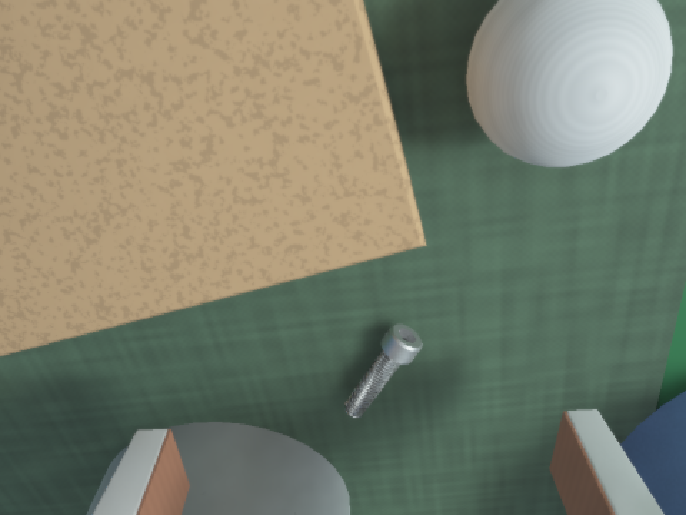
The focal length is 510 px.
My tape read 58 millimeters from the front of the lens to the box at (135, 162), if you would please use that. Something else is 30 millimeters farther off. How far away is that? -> 88 millimeters.
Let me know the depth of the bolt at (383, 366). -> 107 millimeters.
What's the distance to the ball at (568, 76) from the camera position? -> 57 millimeters.
